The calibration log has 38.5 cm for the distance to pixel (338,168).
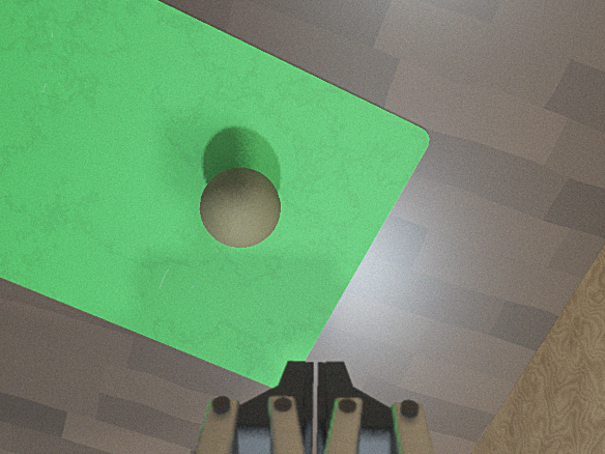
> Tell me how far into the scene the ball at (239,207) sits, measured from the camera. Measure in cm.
Around 34.3 cm
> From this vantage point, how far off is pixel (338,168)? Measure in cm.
38.5 cm
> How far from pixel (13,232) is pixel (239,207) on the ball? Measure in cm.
Around 21.7 cm
